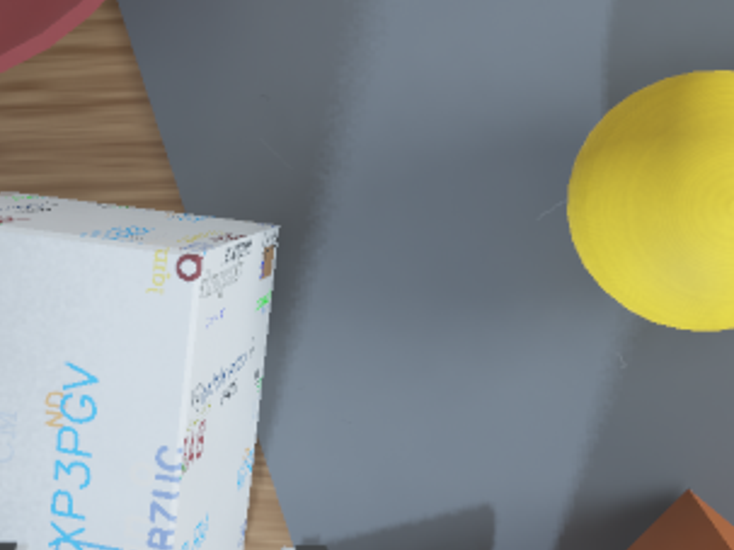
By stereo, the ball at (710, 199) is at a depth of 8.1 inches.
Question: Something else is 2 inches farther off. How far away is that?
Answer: It works out to 10.1 inches.

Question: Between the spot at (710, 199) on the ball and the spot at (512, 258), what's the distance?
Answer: 2.7 inches

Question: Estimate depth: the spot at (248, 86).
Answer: It's 10.6 inches away.

